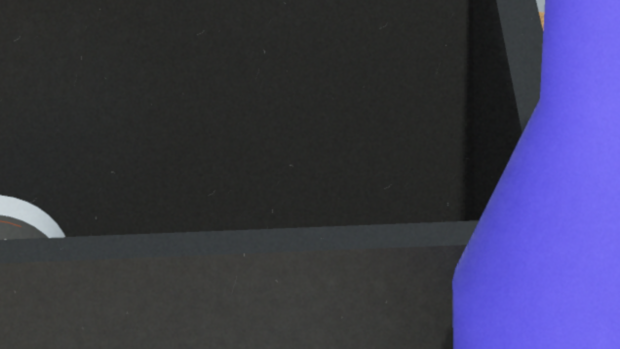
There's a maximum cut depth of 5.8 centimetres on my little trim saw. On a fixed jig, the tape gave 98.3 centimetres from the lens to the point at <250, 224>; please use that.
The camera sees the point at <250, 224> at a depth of 98.3 centimetres.
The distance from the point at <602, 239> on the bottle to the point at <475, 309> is 4 centimetres.
